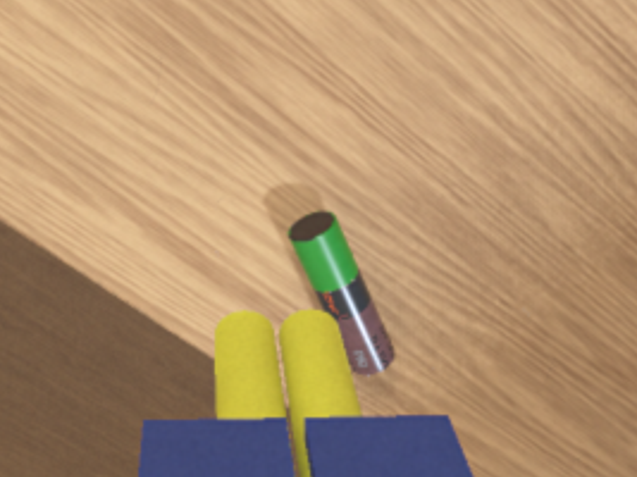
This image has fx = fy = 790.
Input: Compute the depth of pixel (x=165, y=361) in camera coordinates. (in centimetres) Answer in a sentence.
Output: The camera sees pixel (x=165, y=361) at a depth of 114.5 cm.
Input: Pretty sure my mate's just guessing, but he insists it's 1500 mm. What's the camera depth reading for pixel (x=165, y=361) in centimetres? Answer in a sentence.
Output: Pixel (x=165, y=361) is at a depth of 114.5 cm.
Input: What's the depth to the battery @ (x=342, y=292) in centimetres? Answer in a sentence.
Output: Measured from the camera, the battery @ (x=342, y=292) is 22.3 cm away.
